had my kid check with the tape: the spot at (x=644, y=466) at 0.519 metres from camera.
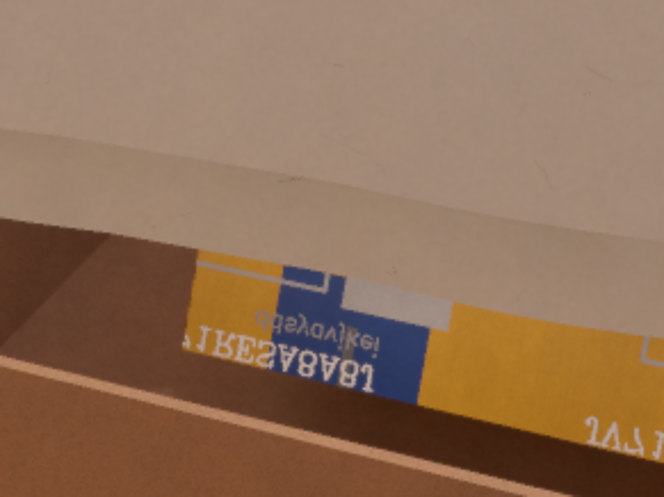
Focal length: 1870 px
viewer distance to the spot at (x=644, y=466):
0.519 metres.
